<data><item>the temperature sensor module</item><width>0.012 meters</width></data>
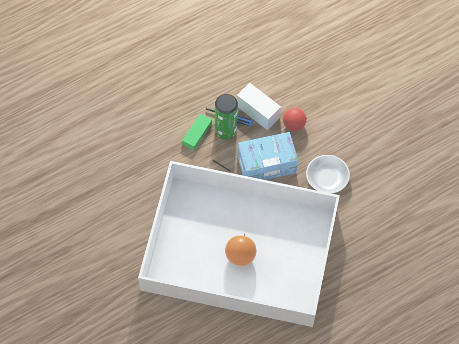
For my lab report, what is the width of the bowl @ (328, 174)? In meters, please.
0.1 meters
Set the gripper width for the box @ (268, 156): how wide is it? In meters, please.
0.13 meters
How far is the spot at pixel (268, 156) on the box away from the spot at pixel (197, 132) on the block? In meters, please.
0.2 meters
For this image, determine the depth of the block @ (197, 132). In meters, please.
3.02 meters
